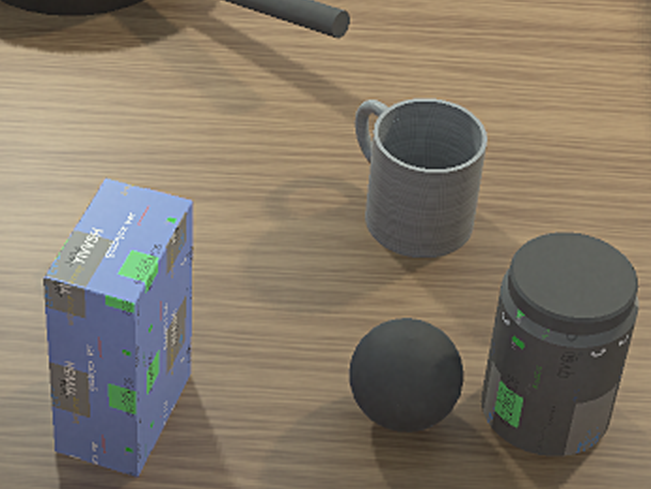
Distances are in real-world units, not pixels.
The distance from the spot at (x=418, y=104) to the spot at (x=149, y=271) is 32 cm.
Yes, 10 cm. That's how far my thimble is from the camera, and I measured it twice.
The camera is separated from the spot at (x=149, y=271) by 106.2 cm.
